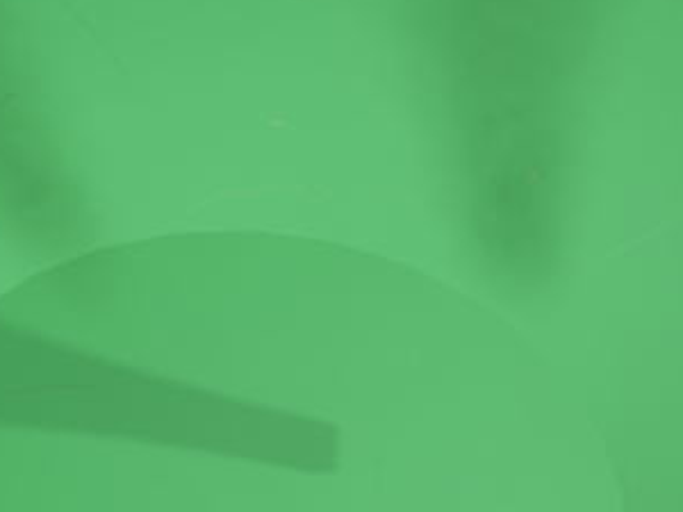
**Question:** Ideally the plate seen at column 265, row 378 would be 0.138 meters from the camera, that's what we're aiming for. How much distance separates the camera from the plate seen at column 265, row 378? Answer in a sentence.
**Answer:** The camera is 0.145 meters from the plate seen at column 265, row 378.

